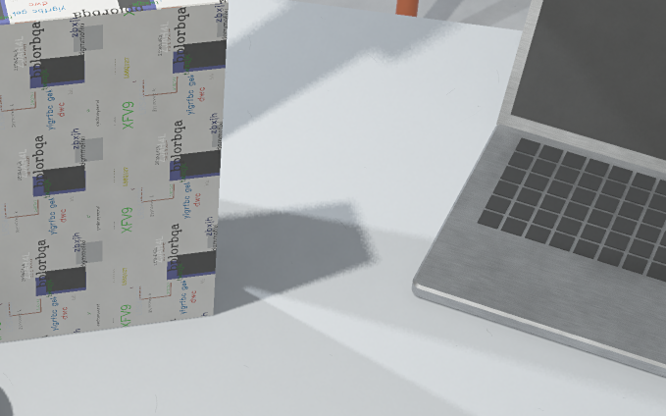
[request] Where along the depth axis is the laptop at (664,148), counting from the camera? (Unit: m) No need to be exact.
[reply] 1.7 m.
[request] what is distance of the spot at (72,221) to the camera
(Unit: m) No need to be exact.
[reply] 1.5 m.
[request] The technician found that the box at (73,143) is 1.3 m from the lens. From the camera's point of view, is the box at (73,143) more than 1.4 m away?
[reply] No.
